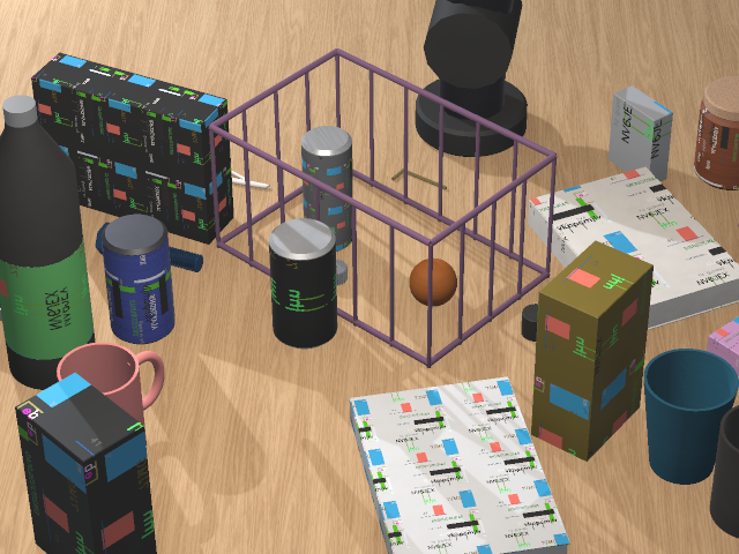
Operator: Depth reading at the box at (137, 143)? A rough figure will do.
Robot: 2.2 m
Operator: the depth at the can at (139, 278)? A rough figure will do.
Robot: 2.1 m
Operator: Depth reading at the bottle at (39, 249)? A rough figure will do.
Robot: 2 m
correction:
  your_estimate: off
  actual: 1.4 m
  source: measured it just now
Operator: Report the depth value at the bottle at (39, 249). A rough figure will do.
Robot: 1.4 m
